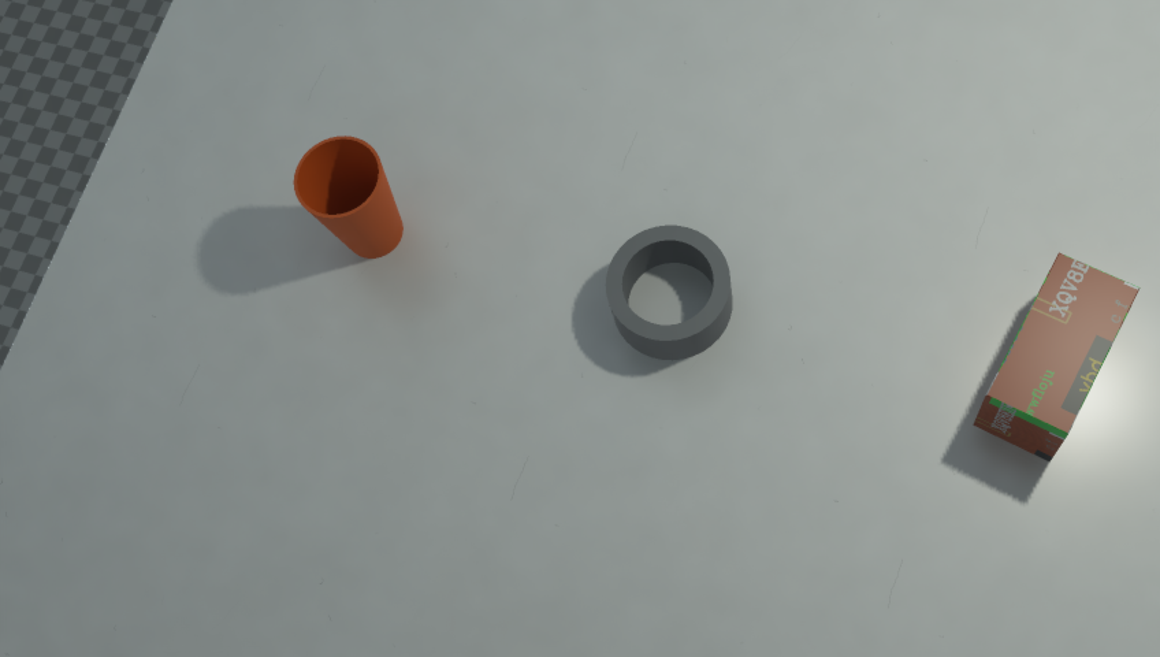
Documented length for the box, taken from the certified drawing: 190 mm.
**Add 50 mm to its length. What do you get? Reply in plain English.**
That would be 240 mm.

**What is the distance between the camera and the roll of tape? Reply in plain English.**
It's 1504 mm away.

